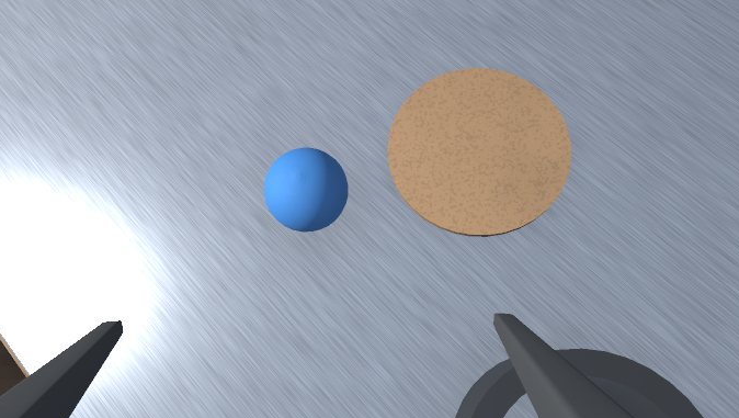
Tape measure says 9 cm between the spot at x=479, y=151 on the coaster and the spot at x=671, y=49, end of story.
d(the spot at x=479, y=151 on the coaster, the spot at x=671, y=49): 9 cm
